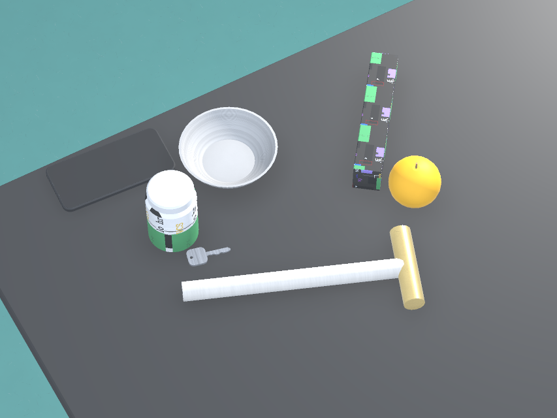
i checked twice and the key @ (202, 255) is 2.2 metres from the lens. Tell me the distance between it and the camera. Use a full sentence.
The camera sees the key @ (202, 255) at a depth of 2.2 metres.
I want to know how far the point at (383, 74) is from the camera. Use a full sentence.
The distance between the lens and the point at (383, 74) is 2.3 metres.
